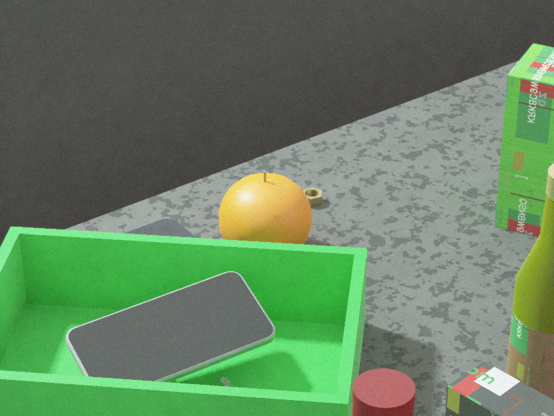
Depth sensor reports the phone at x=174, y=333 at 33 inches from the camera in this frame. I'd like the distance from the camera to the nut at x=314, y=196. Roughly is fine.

40 inches

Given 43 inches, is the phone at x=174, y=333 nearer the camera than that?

yes

